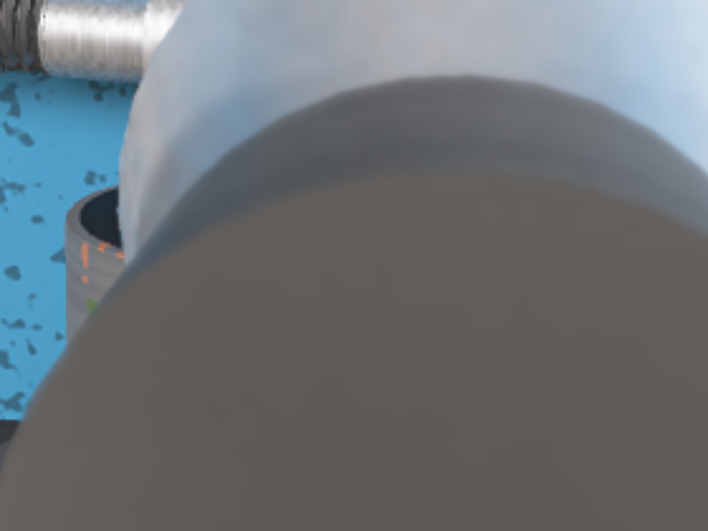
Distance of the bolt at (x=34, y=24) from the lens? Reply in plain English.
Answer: The bolt at (x=34, y=24) has a depth from the camera of 14.1 cm.
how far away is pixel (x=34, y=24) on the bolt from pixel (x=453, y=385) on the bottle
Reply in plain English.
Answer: Measured in 3D, the distance from pixel (x=453, y=385) on the bottle to pixel (x=34, y=24) on the bolt is 12 cm.
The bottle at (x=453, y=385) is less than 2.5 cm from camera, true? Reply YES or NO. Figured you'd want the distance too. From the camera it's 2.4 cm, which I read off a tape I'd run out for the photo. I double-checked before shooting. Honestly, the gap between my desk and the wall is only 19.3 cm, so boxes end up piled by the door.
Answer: YES
